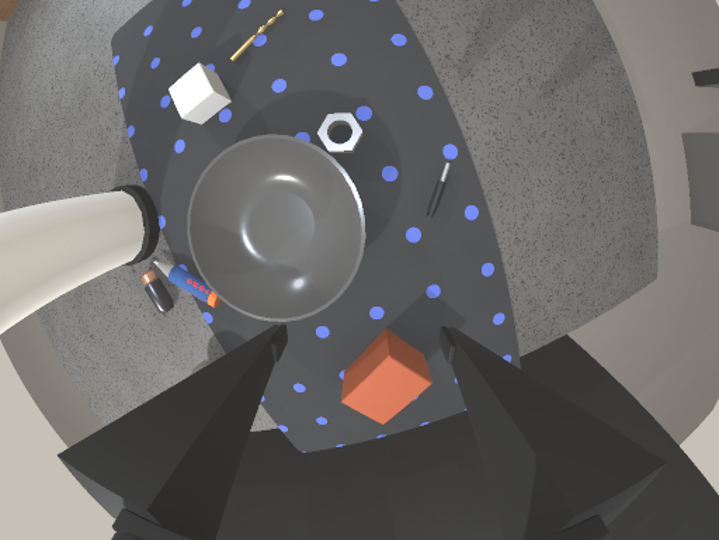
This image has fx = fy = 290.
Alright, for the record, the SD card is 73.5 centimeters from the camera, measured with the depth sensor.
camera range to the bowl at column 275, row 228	25 centimeters.
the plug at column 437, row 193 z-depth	23.4 centimeters.
